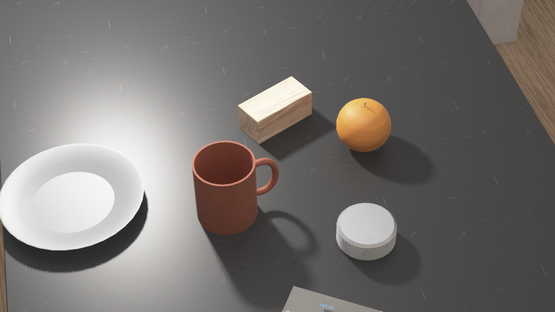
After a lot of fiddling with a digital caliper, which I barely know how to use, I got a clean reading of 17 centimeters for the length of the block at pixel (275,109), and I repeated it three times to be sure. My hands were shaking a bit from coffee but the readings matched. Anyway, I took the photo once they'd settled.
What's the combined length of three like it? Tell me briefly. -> That comes to 51 centimeters.
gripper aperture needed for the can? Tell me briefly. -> Measured across, the can comes to 11 centimeters.
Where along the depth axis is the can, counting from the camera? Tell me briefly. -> In camera coordinates, the can has a depth of 192 centimeters.
